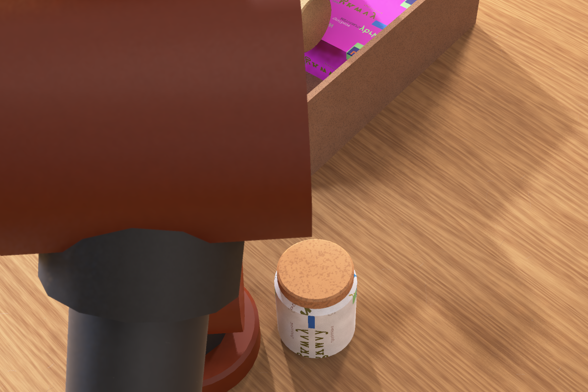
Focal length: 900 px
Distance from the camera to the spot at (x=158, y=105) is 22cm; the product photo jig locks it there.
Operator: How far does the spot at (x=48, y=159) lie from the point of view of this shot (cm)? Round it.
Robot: It's 22cm away.
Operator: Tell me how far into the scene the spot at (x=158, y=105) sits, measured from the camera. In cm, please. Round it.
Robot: It's 22cm.
